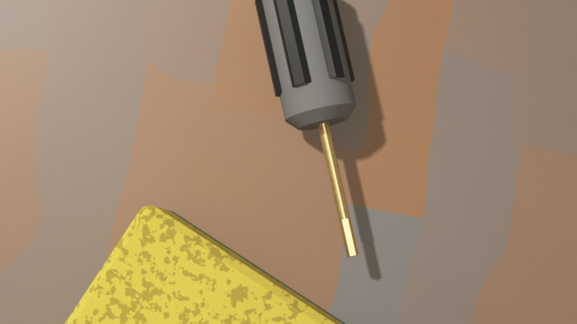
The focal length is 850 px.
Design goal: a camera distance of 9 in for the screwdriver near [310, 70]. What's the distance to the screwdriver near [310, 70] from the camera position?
Roughly 8.7 in.
